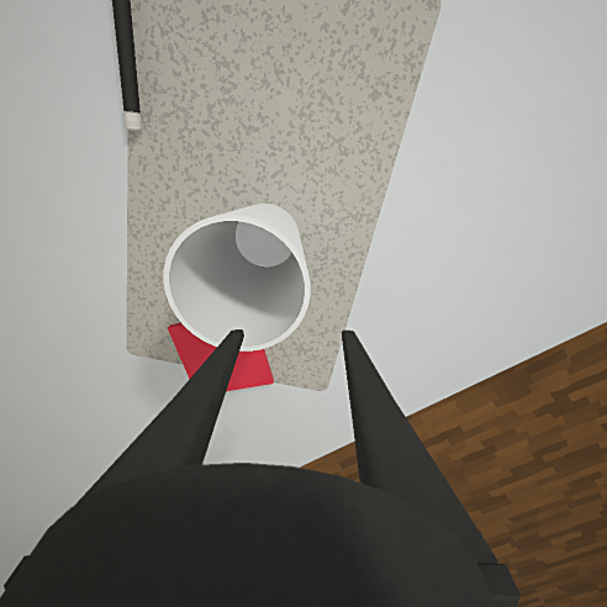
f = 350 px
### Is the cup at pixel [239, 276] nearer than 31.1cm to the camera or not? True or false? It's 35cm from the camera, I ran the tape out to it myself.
False

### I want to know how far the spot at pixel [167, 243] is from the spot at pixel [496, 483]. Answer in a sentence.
It comes to 190.7cm.

